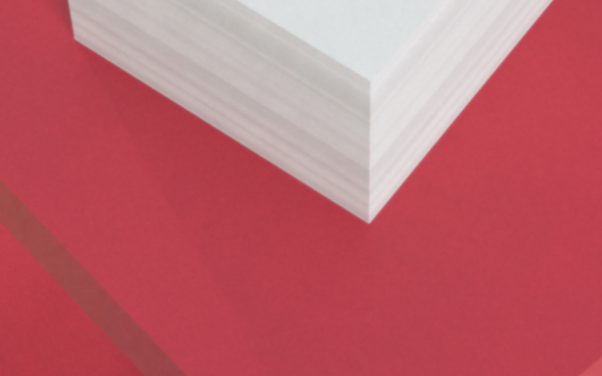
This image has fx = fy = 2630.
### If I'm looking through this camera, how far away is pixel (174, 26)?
33.9 centimeters.

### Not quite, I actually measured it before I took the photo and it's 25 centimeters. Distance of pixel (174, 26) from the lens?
25 centimeters.

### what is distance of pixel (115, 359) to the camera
41.1 centimeters.

